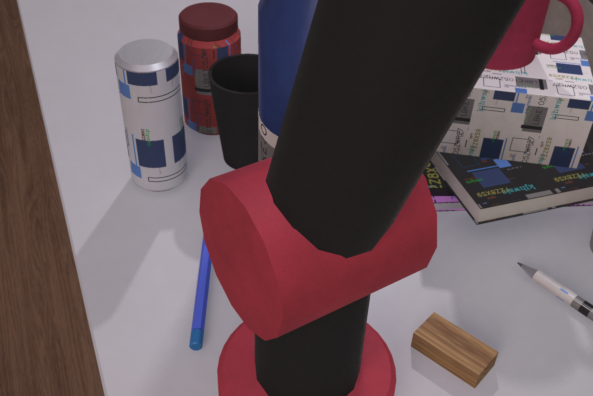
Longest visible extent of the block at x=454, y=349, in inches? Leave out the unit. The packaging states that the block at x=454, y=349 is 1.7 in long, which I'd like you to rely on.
1.7

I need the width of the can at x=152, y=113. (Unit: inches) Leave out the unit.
1.5

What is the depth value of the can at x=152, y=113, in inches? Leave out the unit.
18.1

